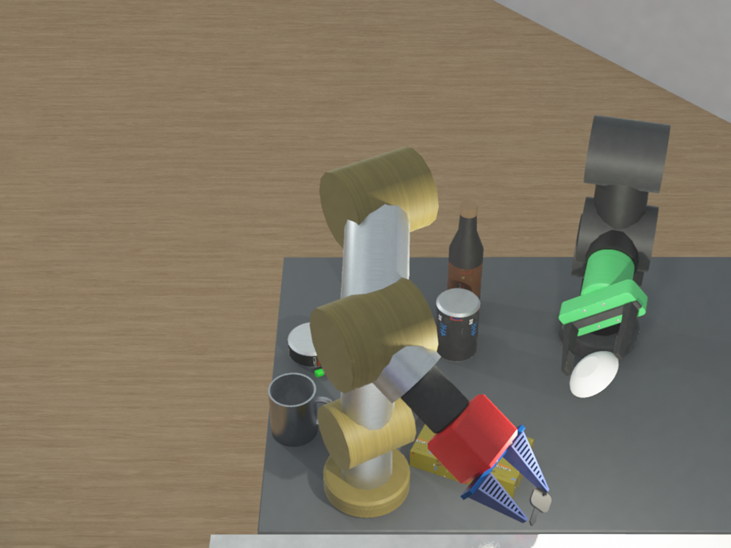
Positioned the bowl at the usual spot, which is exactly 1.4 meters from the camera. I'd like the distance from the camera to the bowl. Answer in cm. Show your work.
Distance from the camera ≈ 140.0 cm (from the question)
So the depth is 140.0 cm.
